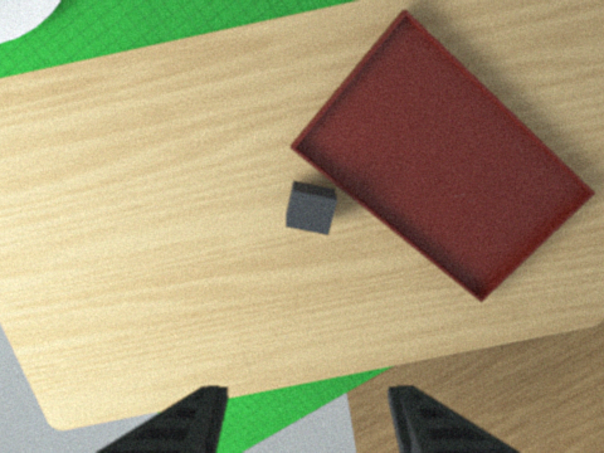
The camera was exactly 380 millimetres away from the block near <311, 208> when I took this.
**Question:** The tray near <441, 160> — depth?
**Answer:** about 395 millimetres

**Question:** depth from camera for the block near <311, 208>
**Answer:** 380 millimetres

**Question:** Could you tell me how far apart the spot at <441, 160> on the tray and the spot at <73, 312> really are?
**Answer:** about 315 millimetres

